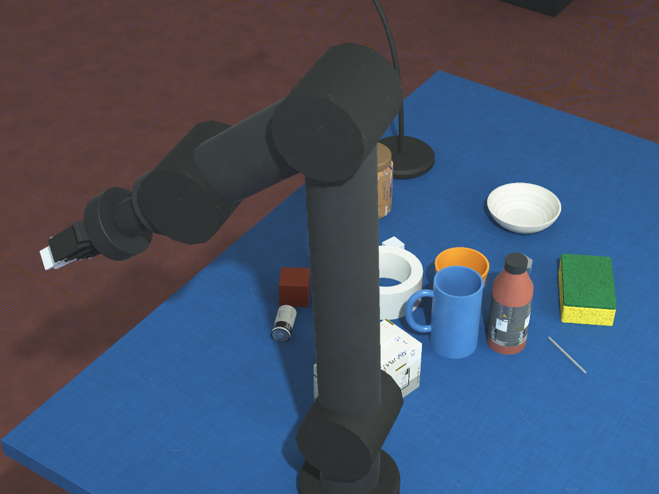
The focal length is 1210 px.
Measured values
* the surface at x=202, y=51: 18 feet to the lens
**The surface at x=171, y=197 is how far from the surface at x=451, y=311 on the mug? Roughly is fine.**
Between the surface at x=451, y=311 on the mug and the surface at x=171, y=197, the distance is 2 feet.

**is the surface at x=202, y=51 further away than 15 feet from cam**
Yes.

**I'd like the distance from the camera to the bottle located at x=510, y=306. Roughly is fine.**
Along the camera's viewing axis, the bottle located at x=510, y=306 is 7 feet out.

